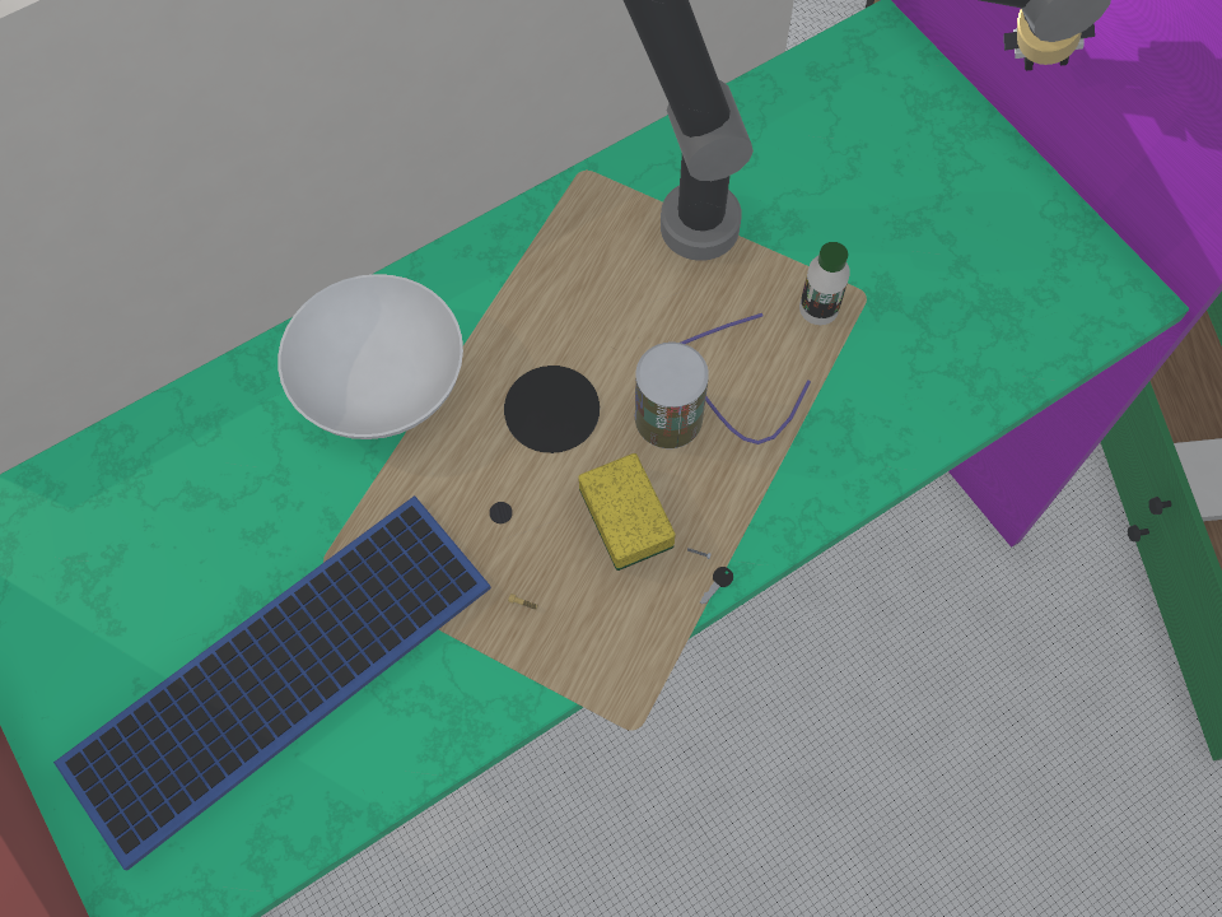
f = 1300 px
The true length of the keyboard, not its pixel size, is 0.43 metres.
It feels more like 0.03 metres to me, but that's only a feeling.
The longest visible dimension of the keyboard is 0.43 metres.
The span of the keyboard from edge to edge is 0.13 metres.
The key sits 1.34 metres from the camera.
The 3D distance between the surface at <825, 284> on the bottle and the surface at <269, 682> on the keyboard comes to 0.71 metres.
